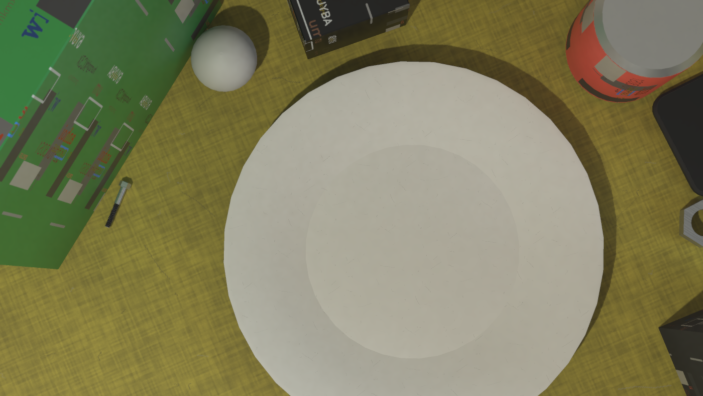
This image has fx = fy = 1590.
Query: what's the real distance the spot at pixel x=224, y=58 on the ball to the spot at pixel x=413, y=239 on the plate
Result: Roughly 15.9 centimeters
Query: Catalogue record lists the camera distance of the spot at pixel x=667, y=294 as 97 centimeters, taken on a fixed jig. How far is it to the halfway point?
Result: 48.5 centimeters
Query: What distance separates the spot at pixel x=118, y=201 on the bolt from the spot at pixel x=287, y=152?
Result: Roughly 10.8 centimeters
